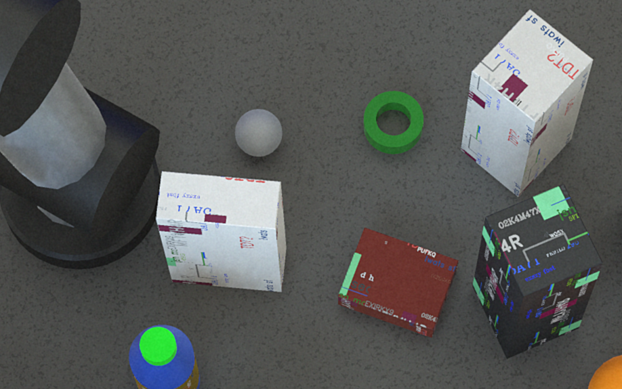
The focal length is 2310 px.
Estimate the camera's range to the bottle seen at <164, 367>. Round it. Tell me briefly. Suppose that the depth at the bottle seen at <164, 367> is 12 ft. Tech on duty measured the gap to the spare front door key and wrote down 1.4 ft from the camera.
The camera sees the bottle seen at <164, 367> at a depth of 12 ft.
